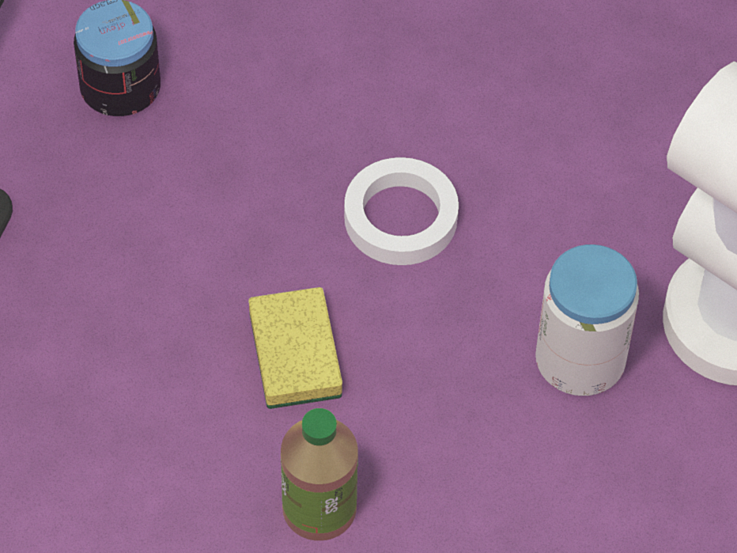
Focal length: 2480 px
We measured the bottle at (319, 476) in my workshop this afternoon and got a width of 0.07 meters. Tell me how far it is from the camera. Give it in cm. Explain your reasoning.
True size ≈ 7.0 cm (your figure)
Endpoints: (281, 474), (357, 474)
Size in the image = 357 − 281 = 76 px
Distance from the camera = focal length × true size / size in the image = 2480 × 7.0 / 76 = 228.4 cm
